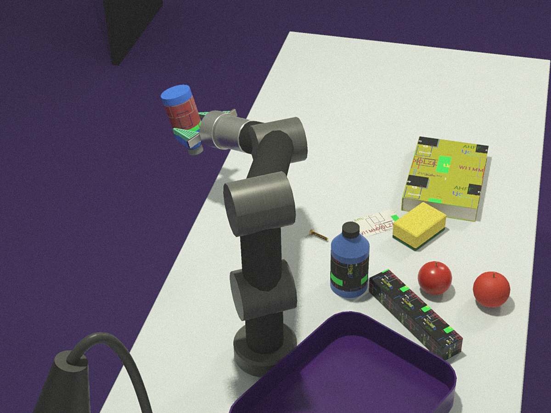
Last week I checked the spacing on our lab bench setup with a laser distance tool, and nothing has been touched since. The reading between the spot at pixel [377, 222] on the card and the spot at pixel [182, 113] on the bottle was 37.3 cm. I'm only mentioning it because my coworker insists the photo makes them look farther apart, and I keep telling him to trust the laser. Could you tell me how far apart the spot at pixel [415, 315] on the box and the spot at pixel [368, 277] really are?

It comes to 11.2 cm.

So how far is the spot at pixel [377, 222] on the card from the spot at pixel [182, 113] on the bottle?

37.3 cm

